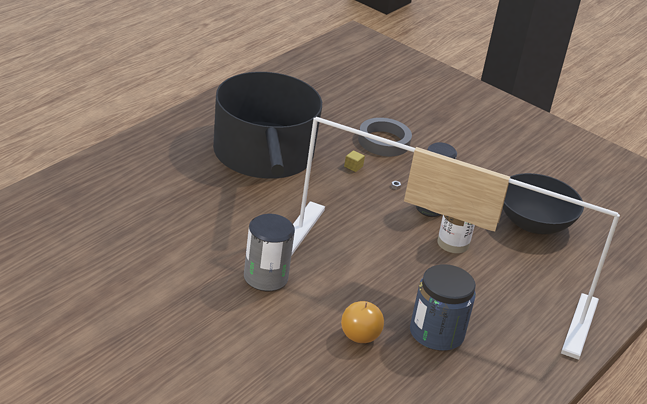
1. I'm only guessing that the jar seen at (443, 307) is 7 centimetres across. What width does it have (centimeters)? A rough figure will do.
9
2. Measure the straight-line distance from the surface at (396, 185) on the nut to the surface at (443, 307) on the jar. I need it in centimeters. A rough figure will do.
45
